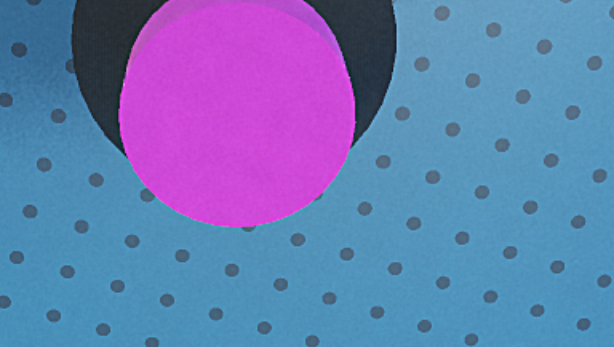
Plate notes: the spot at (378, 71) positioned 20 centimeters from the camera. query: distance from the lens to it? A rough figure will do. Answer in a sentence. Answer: In camera coordinates, the spot at (378, 71) has a depth of 20 centimeters.
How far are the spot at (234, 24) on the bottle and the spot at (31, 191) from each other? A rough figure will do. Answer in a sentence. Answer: The segment joining the spot at (234, 24) on the bottle and the spot at (31, 191) has a length of 14 centimeters.
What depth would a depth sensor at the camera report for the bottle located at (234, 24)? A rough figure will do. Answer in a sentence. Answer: Along the camera's viewing axis, the bottle located at (234, 24) is 17 centimeters out.
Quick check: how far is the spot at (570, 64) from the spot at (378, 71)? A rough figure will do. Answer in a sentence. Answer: Between the spot at (570, 64) and the spot at (378, 71), the distance is 10 centimeters.
